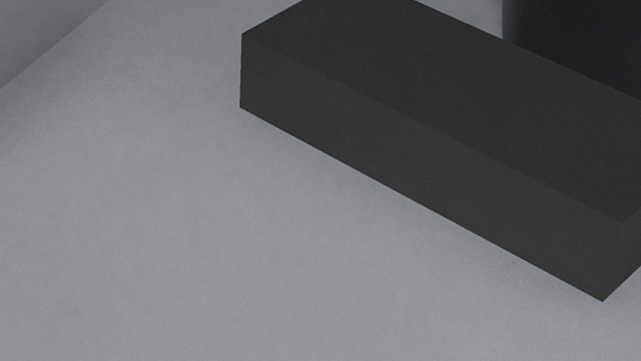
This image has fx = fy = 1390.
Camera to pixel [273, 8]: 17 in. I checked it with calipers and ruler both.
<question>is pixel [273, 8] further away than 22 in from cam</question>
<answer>nope</answer>
